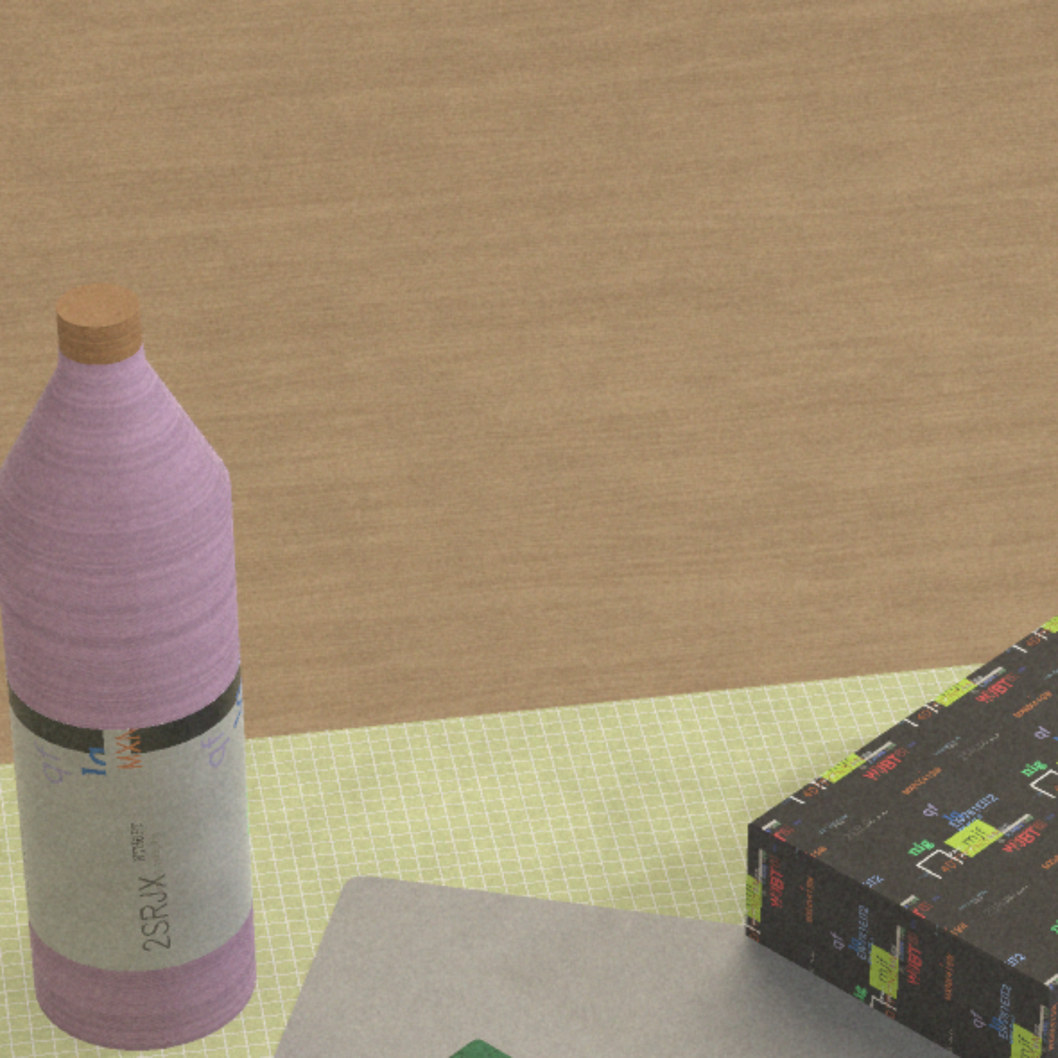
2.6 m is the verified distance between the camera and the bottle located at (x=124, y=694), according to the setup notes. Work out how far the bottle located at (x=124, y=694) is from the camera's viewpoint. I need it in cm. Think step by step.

Depth ≈ 260.0 cm, as given
So the depth is 260.0 cm.
